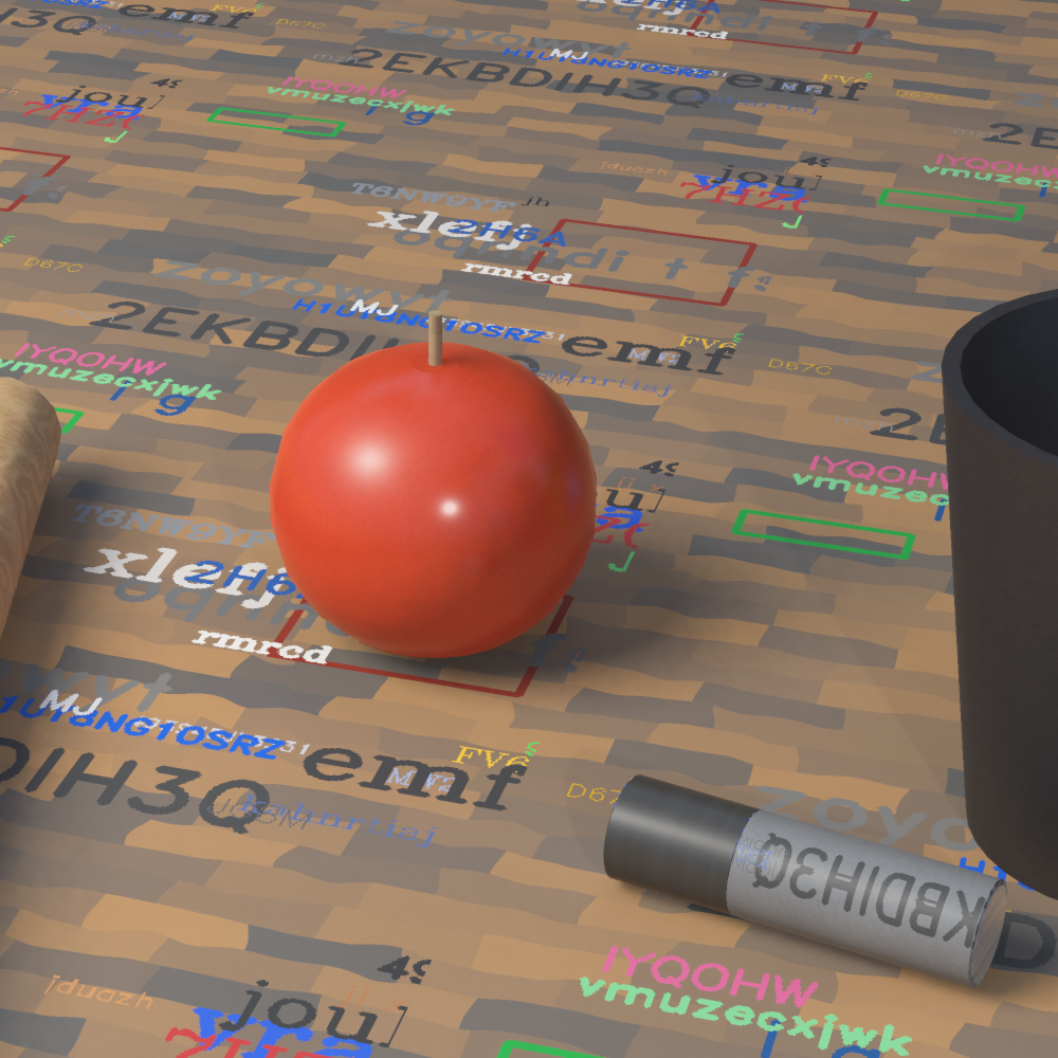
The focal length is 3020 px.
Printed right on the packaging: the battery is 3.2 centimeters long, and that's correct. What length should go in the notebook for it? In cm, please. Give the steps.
Actual size ≈ 3.2 cm (from the question)
Answer: 3.2 cm
